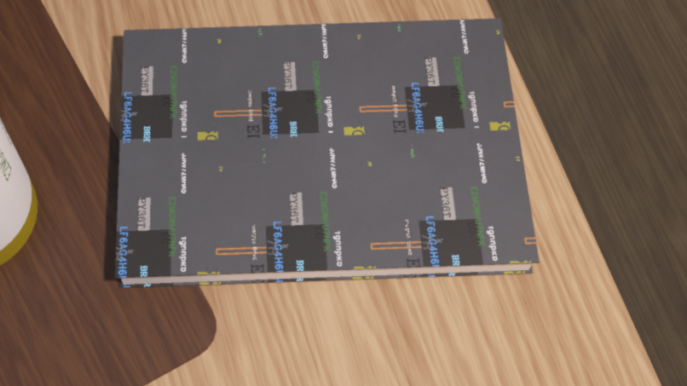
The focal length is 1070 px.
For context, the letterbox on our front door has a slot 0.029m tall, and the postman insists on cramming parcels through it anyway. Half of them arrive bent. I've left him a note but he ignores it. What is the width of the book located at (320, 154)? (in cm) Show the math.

Depth ≈ 54.1 cm
Edge pixels: (318, 24), (327, 281)
Span in the image = √((327 - 318)² + (281 - 24)²) = 257 px
True span = depth · span in the image / focal length = 54.1 · 257 / 1070 = 13.0 cm
